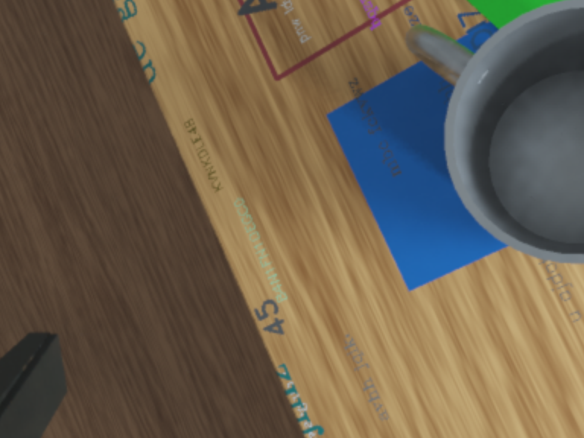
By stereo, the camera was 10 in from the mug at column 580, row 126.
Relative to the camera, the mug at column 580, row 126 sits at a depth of 10 in.
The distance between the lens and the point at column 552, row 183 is 10 in.
